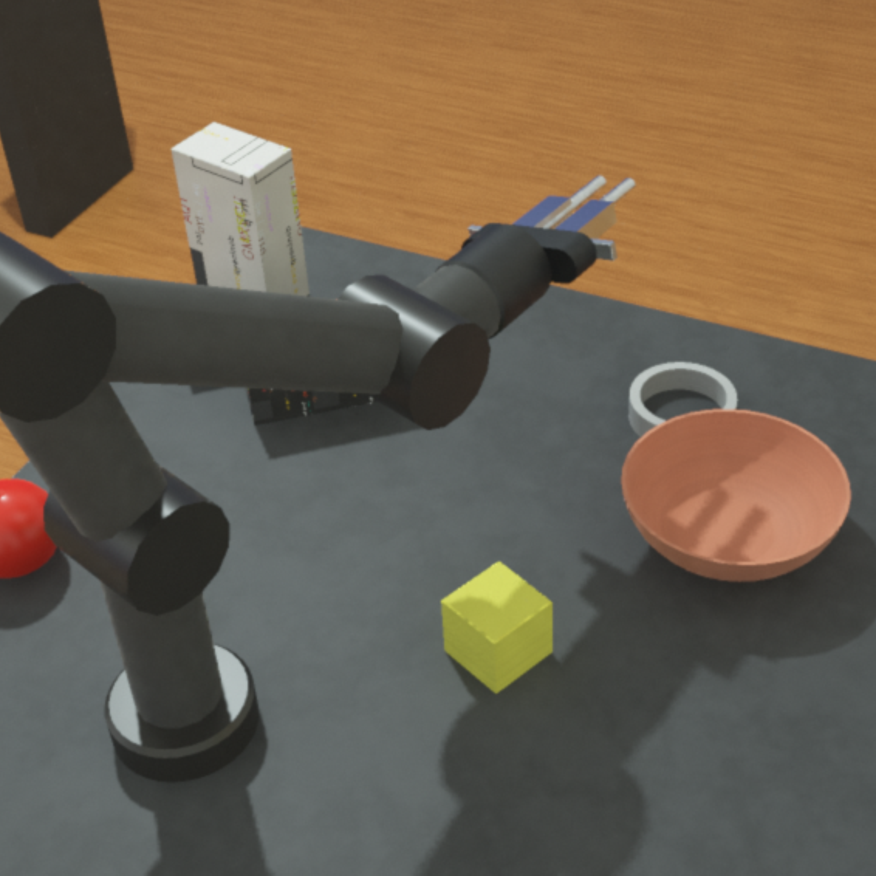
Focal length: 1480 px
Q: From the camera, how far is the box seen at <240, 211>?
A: 134.3 centimetres
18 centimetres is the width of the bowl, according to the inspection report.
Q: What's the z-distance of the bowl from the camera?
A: 125.6 centimetres
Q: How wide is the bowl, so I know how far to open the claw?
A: 18 centimetres
